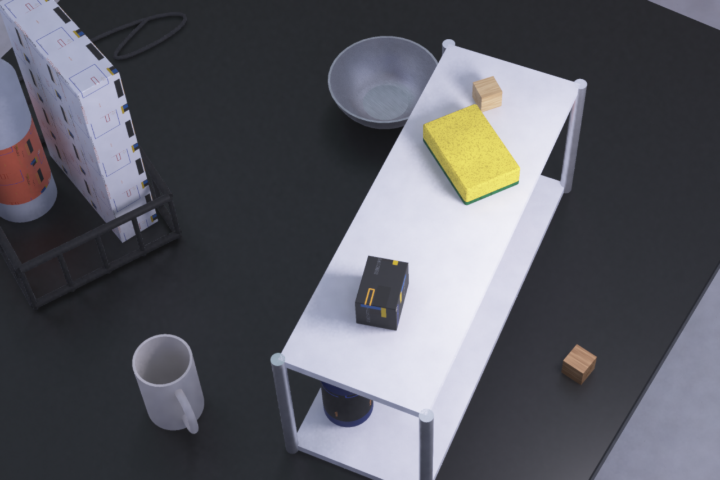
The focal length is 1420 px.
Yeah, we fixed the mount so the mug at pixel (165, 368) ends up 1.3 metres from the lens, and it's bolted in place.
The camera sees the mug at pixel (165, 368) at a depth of 1.3 metres.
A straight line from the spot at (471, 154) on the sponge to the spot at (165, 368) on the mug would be 0.3 metres long.
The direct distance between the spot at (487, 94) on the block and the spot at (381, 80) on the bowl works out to 0.3 metres.
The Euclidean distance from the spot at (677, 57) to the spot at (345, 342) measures 0.6 metres.
